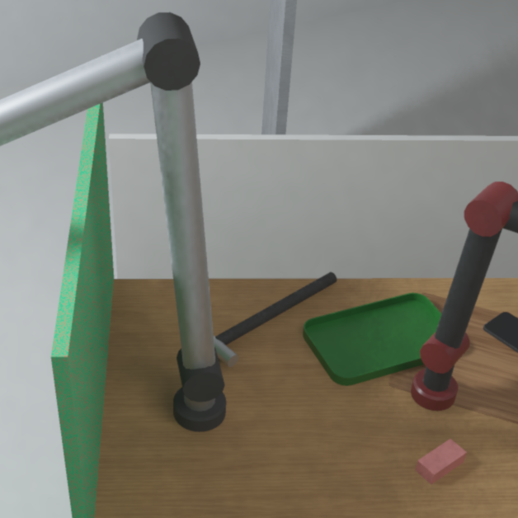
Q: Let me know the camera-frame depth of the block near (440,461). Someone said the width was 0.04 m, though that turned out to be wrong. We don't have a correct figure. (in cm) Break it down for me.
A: Physical span: about 4.1 cm
Edges: (434, 450), (448, 472)
Span in pixels = sqrt((448 - 434)^2 + (472 - 450)^2) = 26 px
Focal length: about 920 px
Distance from the camera = focal length * physical span / span in pixels = 920 * 4.1 / 26 = 145.1 cm
